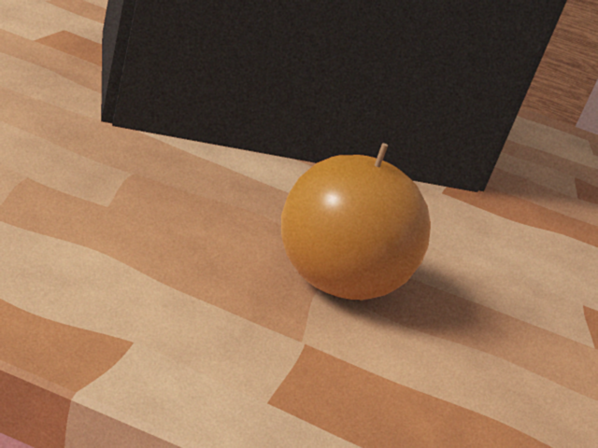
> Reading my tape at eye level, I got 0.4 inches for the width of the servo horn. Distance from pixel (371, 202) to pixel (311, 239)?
About 1.1 inches.
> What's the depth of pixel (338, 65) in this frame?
About 18.2 inches.
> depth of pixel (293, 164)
About 18.9 inches.
